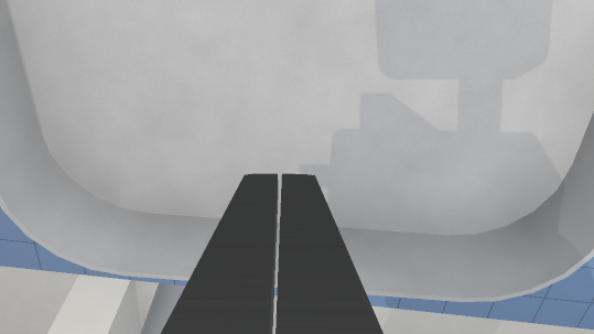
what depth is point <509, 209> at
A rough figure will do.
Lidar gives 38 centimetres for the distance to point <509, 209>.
38 centimetres, as you mentioned.

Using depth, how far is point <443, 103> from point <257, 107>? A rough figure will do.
It comes to 12 centimetres.

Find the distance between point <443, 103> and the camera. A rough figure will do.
It's 33 centimetres away.

